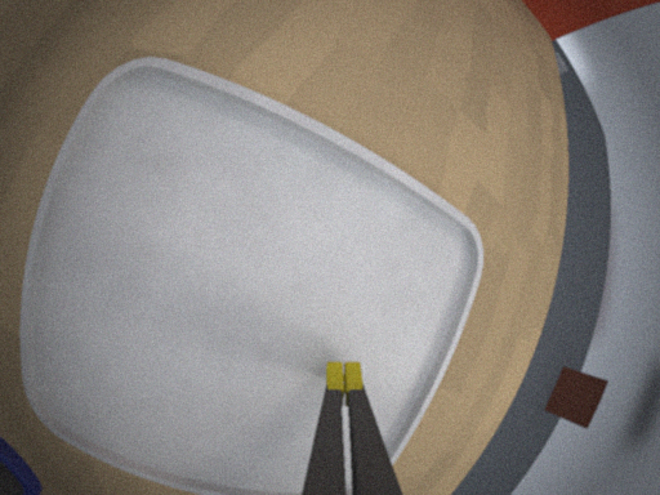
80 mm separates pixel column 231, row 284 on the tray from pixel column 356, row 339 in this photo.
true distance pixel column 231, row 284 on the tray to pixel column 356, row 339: 80 mm
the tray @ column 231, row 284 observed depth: 125 mm
